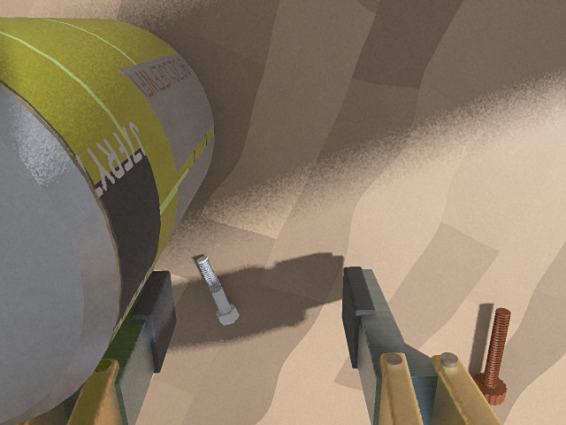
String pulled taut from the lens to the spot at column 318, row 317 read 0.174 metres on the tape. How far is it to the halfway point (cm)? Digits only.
8.7
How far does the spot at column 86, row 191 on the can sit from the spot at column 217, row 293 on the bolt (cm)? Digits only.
10.9
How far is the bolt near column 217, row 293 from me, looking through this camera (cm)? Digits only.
16.5
